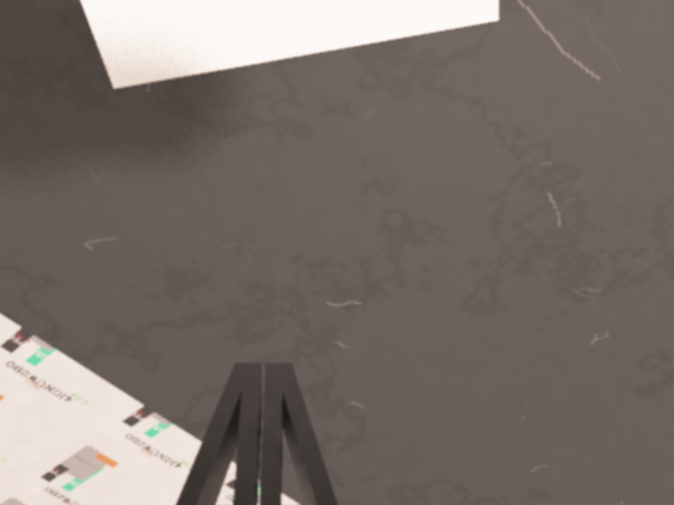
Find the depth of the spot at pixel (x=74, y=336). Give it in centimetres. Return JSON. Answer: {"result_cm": 25}
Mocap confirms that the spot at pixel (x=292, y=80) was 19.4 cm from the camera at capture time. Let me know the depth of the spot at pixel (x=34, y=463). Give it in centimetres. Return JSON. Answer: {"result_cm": 163.8}
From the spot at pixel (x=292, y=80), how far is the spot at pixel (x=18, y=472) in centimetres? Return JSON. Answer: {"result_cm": 172.9}
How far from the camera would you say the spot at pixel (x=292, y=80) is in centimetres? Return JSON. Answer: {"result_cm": 19.4}
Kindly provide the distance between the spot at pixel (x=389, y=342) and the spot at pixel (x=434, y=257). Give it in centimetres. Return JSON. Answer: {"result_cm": 3.9}
